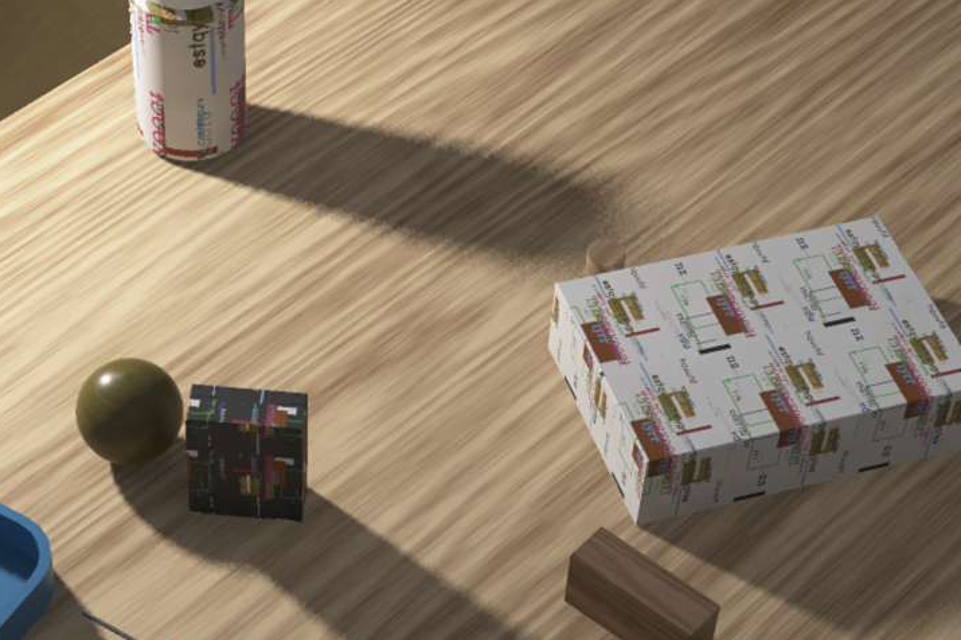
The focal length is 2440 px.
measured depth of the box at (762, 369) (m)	1.5
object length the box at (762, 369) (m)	0.24
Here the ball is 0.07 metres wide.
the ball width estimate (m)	0.07
